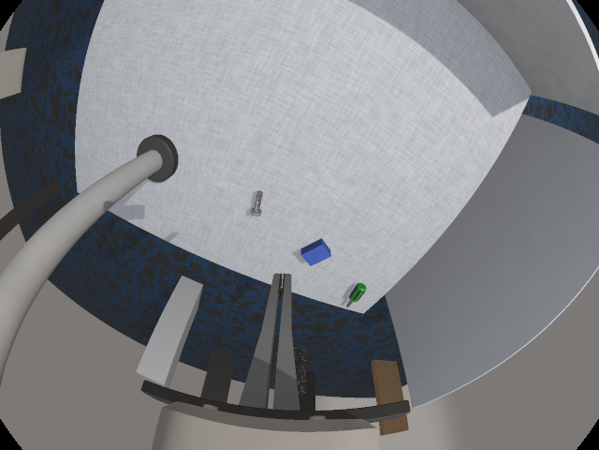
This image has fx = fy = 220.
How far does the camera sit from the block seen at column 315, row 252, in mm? 426 mm
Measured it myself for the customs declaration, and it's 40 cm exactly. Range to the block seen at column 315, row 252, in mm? 400 mm
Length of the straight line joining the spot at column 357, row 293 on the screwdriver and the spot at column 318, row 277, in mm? 93 mm
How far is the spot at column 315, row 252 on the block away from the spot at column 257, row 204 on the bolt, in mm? 135 mm
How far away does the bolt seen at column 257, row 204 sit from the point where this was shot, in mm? 359 mm
